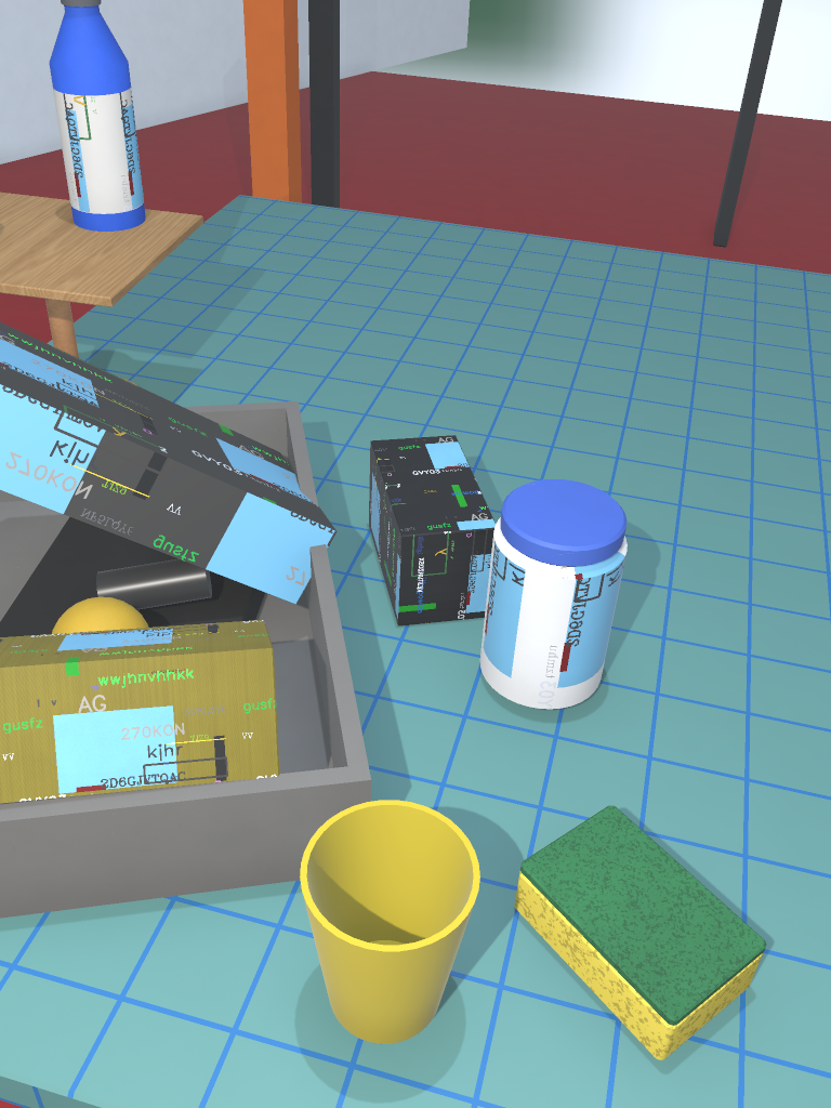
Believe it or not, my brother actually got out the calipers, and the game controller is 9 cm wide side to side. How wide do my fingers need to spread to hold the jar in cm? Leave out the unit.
7.9
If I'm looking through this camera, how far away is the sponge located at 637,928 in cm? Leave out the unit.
51.2
